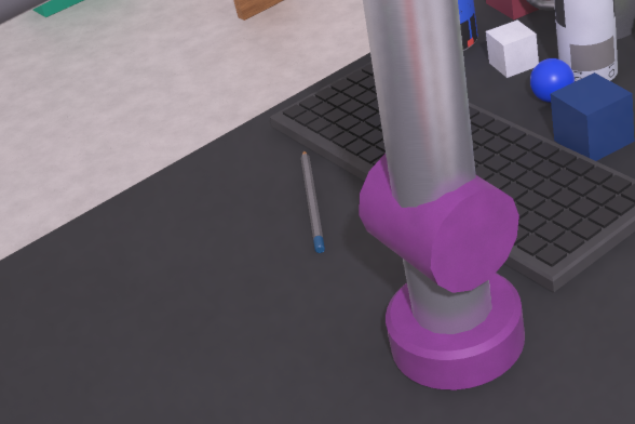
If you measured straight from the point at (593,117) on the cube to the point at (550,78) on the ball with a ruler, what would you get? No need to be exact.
9cm.

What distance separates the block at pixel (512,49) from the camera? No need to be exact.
106cm.

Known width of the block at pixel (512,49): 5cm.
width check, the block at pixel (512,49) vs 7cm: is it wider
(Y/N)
N.

